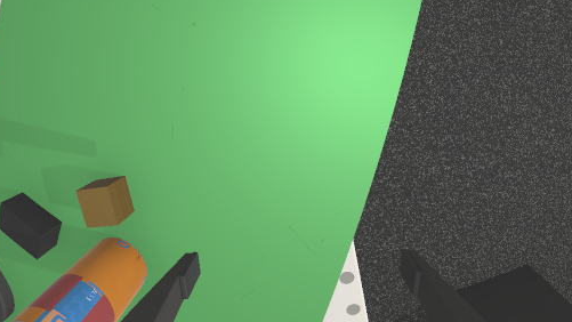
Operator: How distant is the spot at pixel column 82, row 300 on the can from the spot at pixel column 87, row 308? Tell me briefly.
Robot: 6 millimetres
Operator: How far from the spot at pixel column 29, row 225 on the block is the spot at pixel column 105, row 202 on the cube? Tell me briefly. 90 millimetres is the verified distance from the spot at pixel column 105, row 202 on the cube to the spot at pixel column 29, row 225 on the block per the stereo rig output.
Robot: It's 90 millimetres, as stated.
